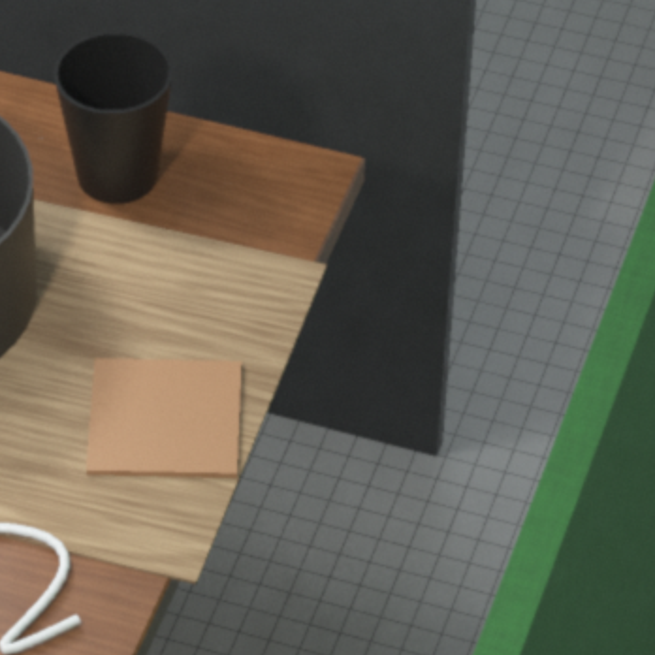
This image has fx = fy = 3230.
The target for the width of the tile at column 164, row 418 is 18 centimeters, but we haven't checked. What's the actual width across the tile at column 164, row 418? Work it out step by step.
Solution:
Distance ≈ 230.1 cm
Endpoints: (92, 416), (238, 419)
Size in pixels = √((238 − 92)² + (419 − 416)²) = 146 px
Real size = distance × size in pixels ÷ focal length = 230.1 × 146 ÷ 3230 = 10.4 cm
